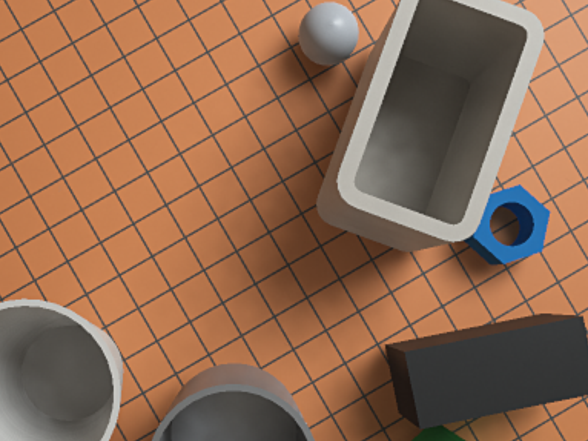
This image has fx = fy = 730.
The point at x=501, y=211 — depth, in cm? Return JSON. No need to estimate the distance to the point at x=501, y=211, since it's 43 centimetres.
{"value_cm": 43}
